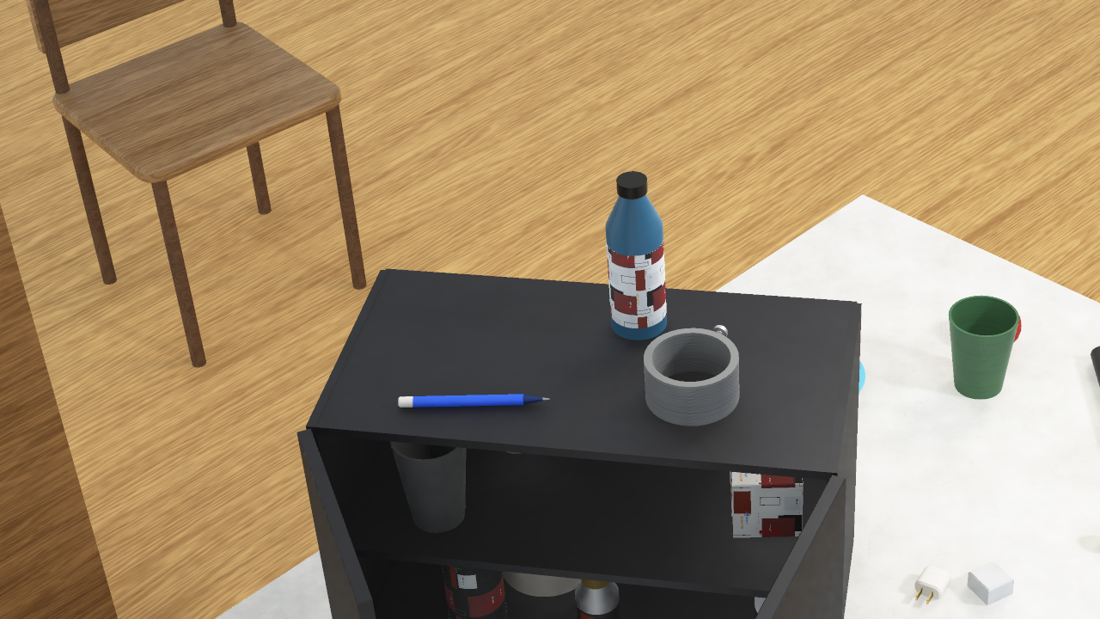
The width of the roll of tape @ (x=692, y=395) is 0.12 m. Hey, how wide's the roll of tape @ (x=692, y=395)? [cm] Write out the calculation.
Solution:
Real span = 12.0 cm (your figure)
There's nothing to calculate: the width is 12.0 cm.
